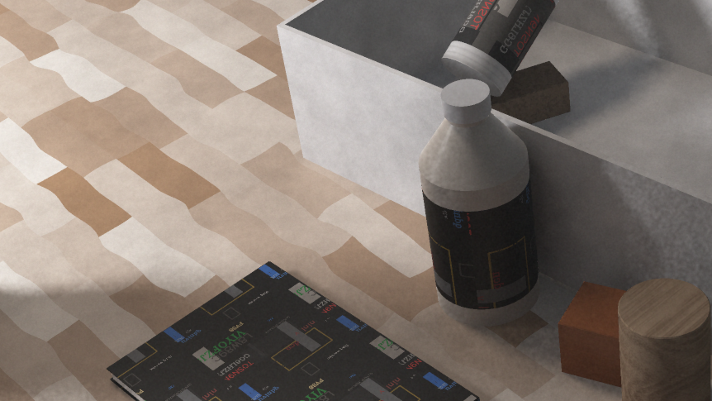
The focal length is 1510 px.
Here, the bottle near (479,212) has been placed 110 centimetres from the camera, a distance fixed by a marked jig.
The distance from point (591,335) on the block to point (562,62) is 43 centimetres.
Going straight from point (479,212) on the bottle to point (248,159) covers 35.2 centimetres.
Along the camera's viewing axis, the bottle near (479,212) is 110 centimetres out.
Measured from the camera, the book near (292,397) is 111.7 centimetres away.
